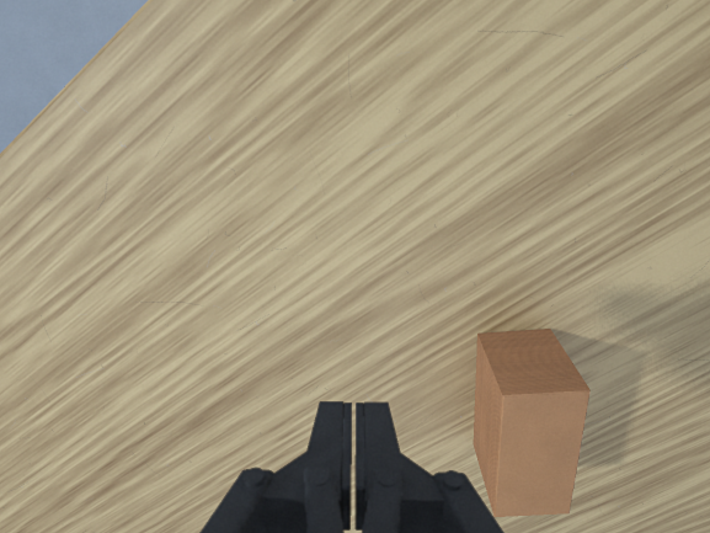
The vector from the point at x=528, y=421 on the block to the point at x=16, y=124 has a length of 1.27m.
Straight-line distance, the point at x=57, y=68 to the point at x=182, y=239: 1.03m.
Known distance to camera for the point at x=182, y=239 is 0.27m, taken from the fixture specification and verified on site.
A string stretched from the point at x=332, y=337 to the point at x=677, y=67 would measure 0.23m.
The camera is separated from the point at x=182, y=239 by 0.27m.
